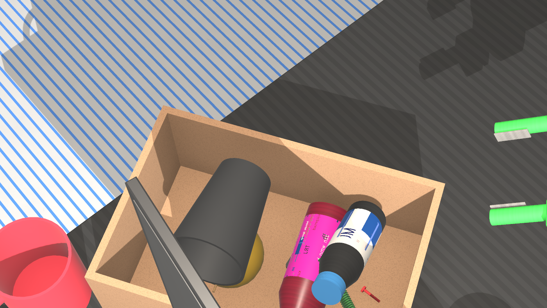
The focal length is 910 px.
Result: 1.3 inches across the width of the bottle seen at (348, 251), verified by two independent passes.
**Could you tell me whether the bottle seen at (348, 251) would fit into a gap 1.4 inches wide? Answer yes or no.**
Yes.

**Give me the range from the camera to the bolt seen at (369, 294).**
The distance between the lens and the bolt seen at (369, 294) is 30.2 inches.

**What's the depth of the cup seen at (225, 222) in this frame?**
Measured from the camera, the cup seen at (225, 222) is 26.7 inches away.

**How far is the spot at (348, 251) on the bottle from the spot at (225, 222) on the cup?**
The straight-line distance between the spot at (348, 251) on the bottle and the spot at (225, 222) on the cup is 3.9 inches.

